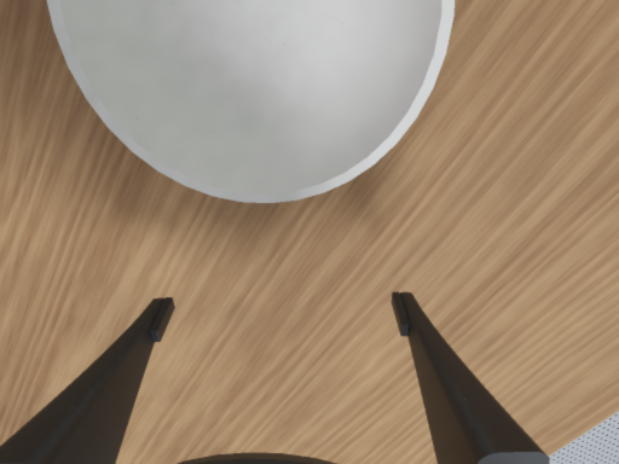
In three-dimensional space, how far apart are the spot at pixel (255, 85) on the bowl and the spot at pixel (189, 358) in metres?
about 0.134 metres

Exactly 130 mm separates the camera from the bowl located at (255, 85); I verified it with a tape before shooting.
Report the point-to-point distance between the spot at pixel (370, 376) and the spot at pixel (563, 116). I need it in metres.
about 0.145 metres

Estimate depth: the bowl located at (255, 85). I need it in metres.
0.13 metres

